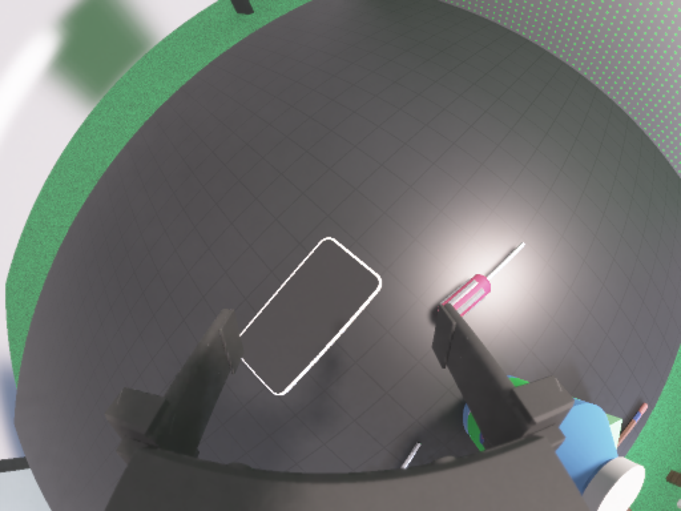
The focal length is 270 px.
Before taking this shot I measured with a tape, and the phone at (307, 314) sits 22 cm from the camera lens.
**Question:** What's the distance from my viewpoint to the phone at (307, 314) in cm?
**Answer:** 22

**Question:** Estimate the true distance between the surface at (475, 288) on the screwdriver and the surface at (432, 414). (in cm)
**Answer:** 11.2

